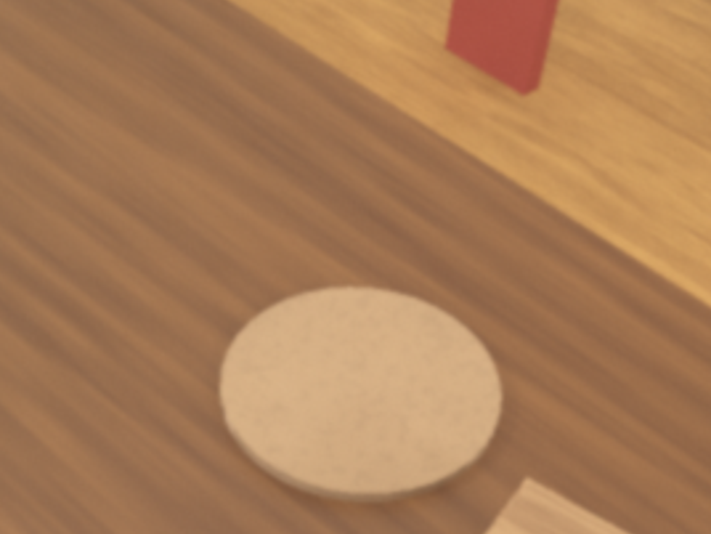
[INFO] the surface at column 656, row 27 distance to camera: 99.7 in
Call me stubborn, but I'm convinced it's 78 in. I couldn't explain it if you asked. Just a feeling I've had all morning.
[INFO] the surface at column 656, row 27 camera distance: 99.7 in
